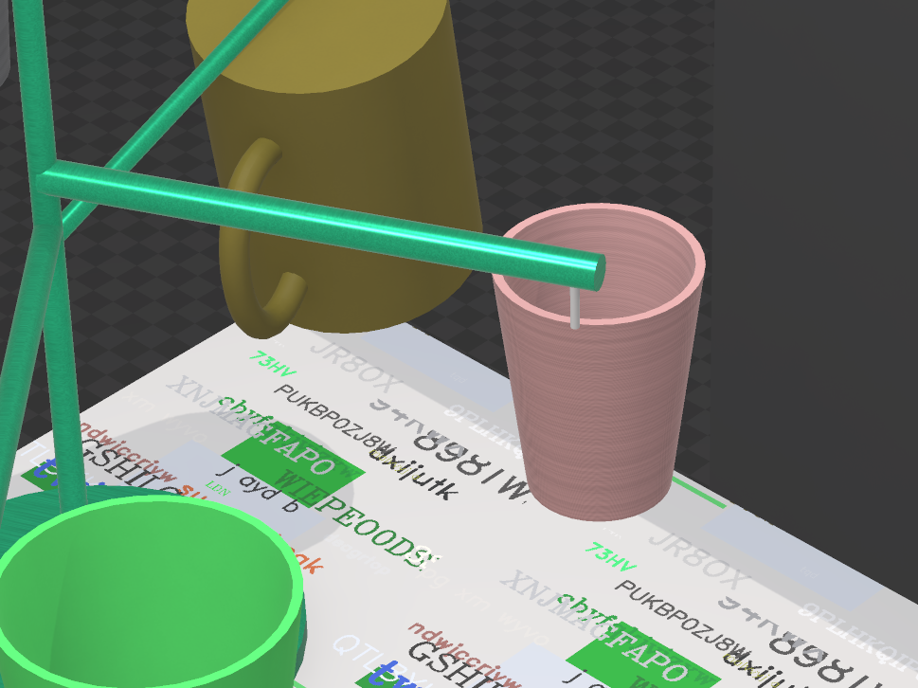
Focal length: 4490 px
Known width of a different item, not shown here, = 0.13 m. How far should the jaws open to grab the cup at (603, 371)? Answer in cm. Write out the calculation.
Distance from the camera ≈ 138.2 cm
Opposite edges: (504, 347), (688, 375)
Span in the image = sqrt((688 - 504)^2 + (375 - 347)^2) = 186 px
Physical span = distance from the camera * span in the image / focal length = 138.2 * 186 / 4490 = 5.7 cm
